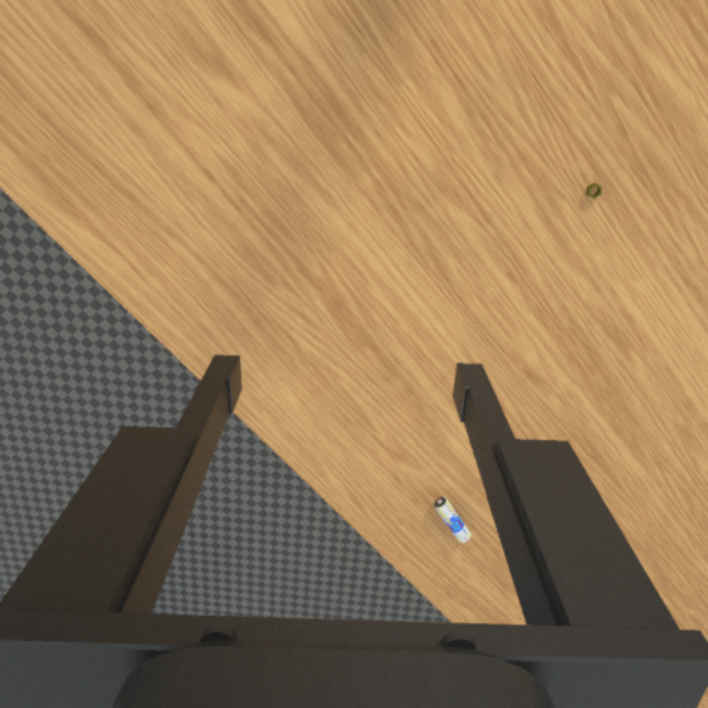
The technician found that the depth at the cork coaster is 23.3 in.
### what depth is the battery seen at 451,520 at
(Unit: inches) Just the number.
21

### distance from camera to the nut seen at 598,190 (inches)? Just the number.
16.2

